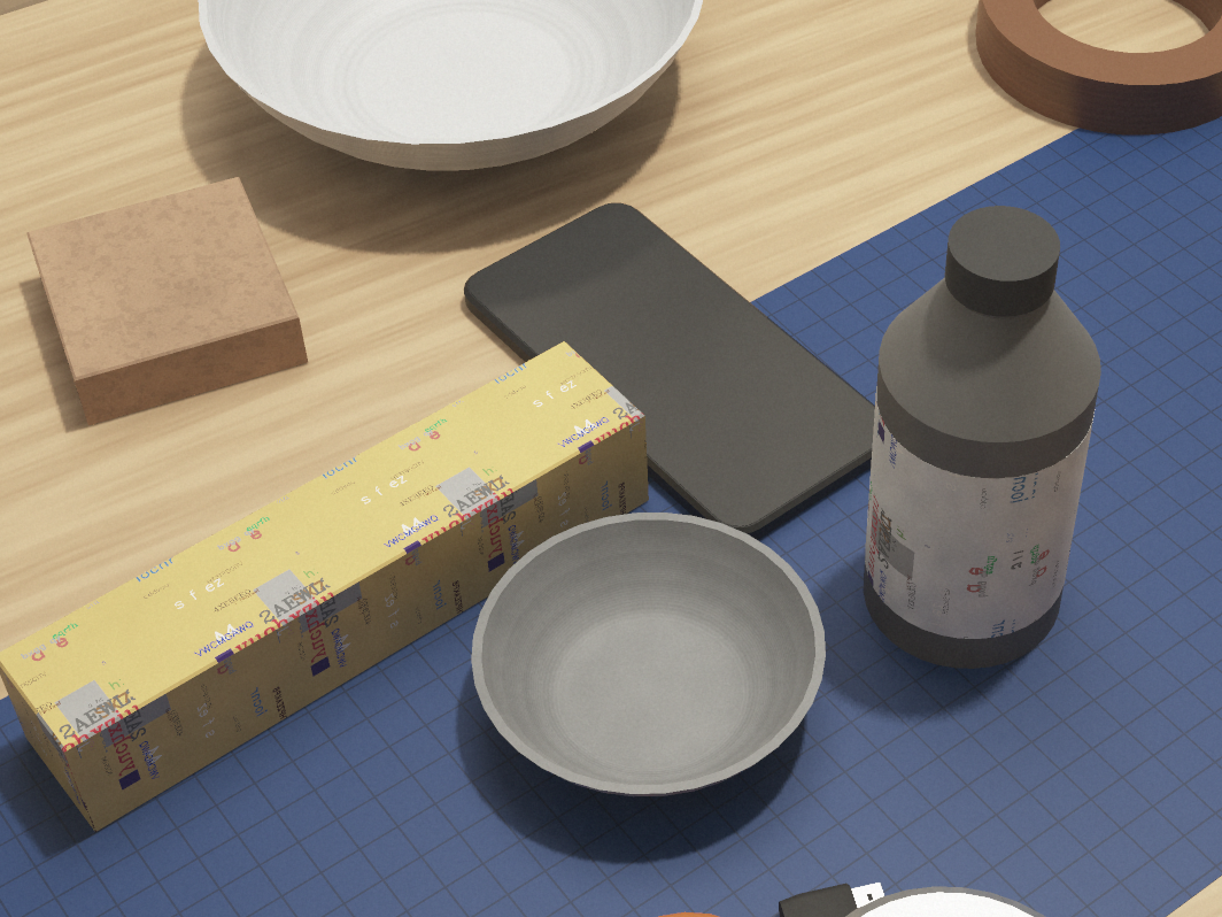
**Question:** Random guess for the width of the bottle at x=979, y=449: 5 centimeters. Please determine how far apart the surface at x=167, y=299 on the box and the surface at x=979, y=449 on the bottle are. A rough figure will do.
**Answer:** 31 centimeters

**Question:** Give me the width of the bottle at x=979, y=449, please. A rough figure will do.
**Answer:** 6 centimeters

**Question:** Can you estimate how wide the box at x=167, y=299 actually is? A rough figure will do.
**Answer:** 8 centimeters

